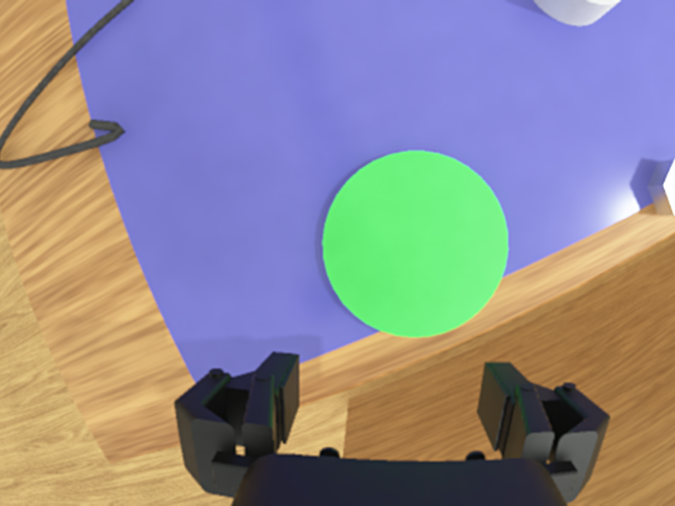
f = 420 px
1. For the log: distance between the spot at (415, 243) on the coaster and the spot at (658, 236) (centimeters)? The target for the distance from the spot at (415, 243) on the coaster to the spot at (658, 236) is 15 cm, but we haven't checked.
Straight line: 15.2 cm.
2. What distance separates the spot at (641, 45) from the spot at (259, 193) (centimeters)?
It comes to 24.6 cm.
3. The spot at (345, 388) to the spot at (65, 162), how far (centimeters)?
Straight line: 21.6 cm.
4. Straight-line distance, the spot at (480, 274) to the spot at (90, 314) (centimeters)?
I'd say 22.7 cm.
